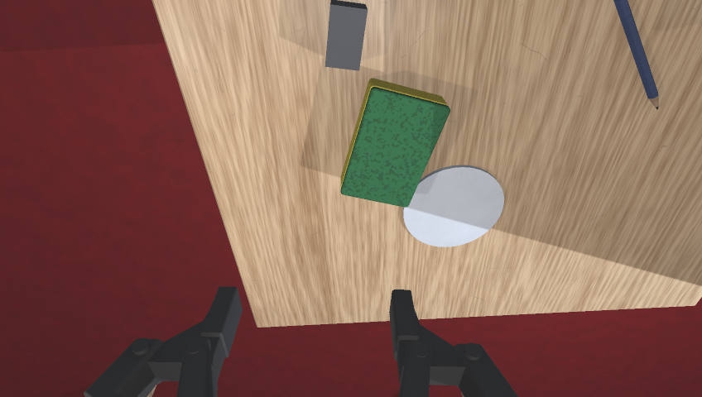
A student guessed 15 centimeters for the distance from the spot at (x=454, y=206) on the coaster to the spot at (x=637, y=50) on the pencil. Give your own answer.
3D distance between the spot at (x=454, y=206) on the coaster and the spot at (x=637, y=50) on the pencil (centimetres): 19
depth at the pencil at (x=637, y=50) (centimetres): 27
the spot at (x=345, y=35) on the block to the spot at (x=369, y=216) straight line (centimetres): 18
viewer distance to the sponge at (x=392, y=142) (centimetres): 29
